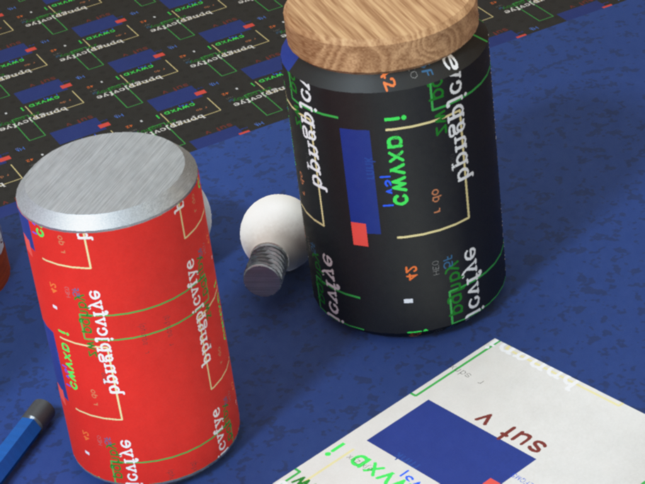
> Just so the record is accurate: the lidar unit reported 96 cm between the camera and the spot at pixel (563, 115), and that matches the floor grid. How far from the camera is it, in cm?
96
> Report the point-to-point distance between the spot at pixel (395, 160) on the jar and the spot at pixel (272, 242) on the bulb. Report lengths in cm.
9.7
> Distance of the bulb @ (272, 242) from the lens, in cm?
84.4
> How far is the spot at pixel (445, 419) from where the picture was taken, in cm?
76.9
